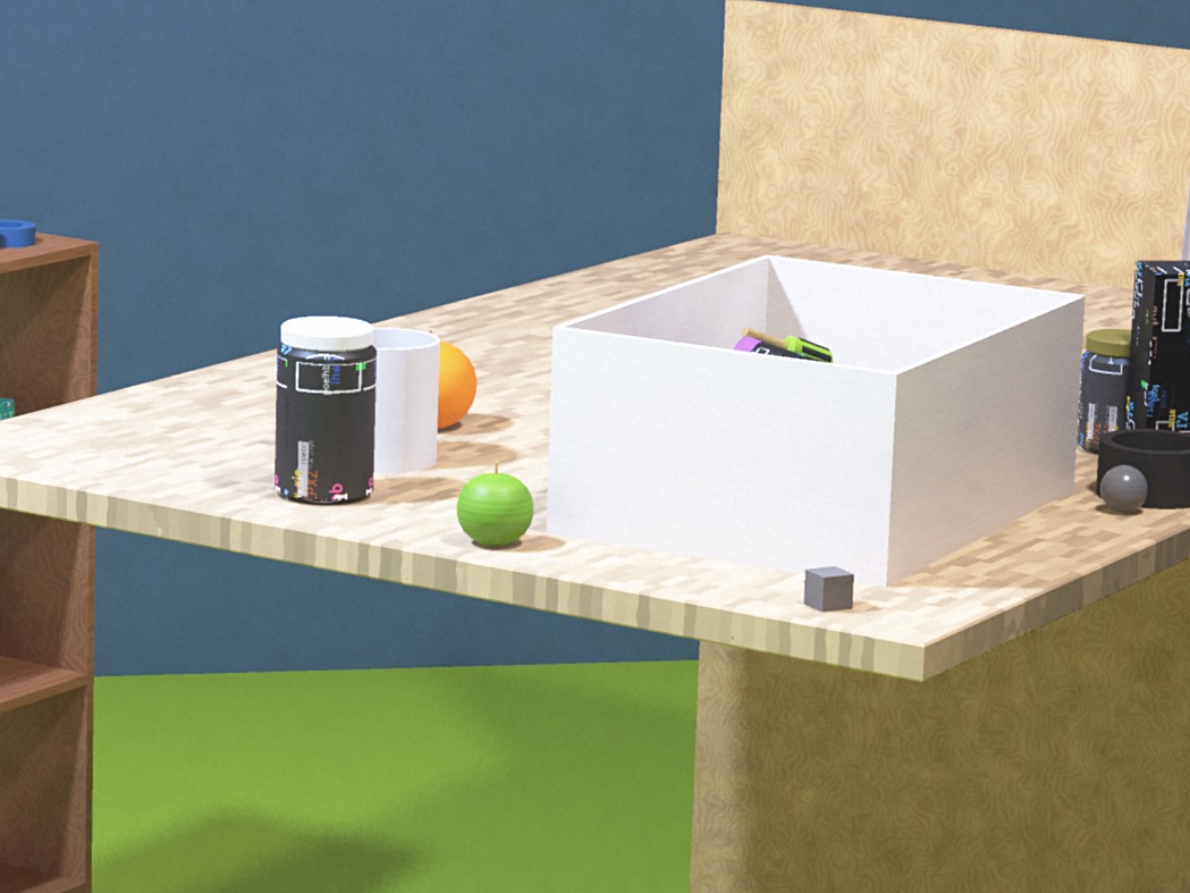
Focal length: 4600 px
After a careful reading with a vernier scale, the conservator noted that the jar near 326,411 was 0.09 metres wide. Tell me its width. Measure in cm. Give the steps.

Real size = 9.0 cm (from the question)
No estimate is needed, so the answer is 9.0 cm.
